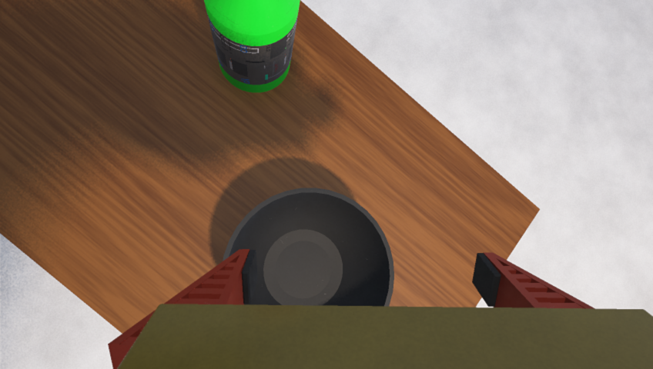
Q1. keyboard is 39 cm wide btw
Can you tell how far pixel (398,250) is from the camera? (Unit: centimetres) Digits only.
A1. 28.8

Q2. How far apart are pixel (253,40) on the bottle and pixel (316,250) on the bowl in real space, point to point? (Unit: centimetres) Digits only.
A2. 14.8

